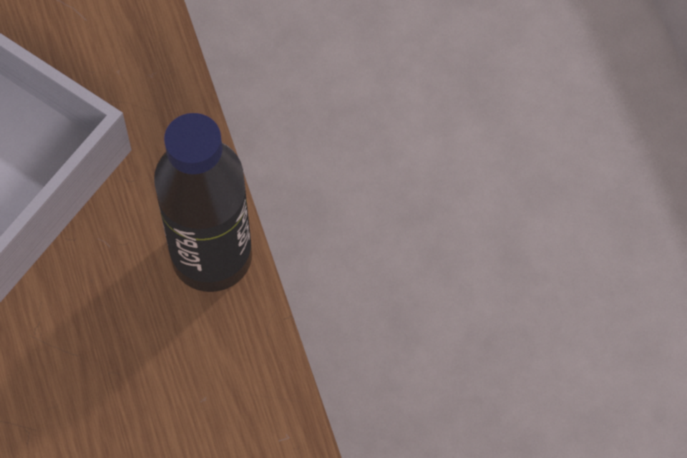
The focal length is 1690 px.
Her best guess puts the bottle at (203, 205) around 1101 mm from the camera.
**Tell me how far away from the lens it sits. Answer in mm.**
~917 mm

